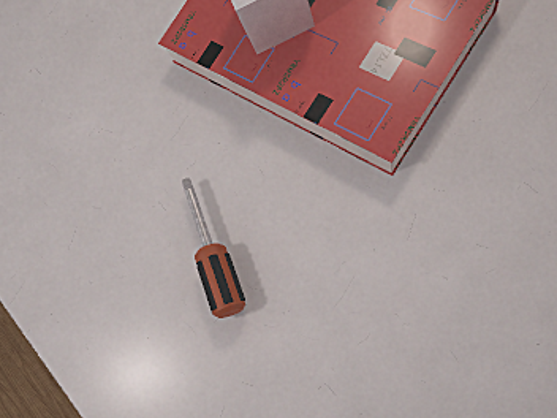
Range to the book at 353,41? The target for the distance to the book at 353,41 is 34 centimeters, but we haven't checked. It's roughly 36.5 centimeters from the lens.
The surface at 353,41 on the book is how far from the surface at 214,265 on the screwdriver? About 19.8 centimeters, straight-line.
